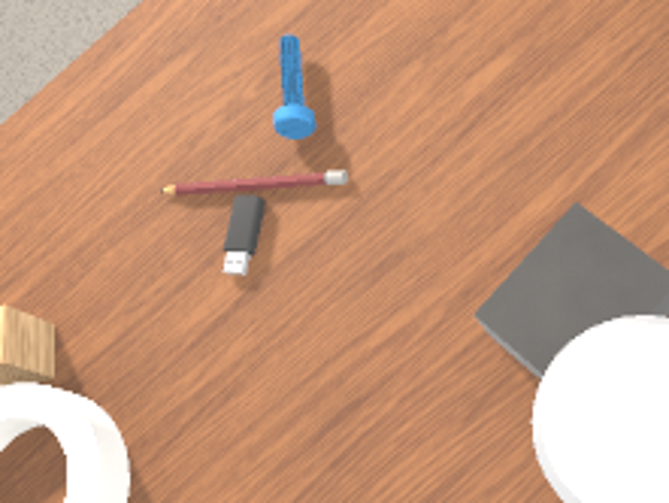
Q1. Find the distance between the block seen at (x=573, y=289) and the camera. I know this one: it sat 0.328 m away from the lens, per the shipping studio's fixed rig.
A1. The answer is 0.328 m.

